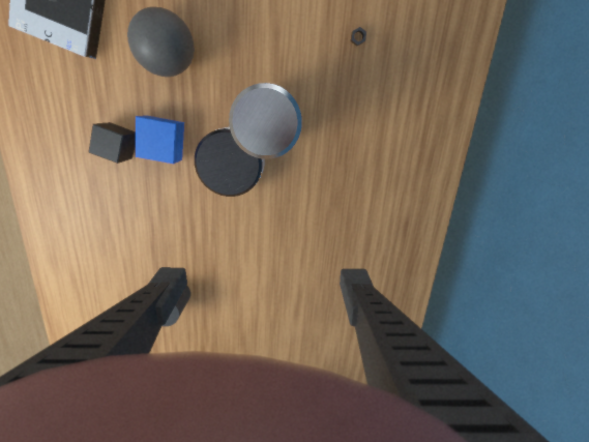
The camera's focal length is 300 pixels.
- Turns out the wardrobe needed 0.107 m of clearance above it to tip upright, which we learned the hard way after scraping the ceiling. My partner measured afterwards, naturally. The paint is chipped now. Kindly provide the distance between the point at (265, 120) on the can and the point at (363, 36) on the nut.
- 0.176 m.
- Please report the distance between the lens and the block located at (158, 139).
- 0.358 m.
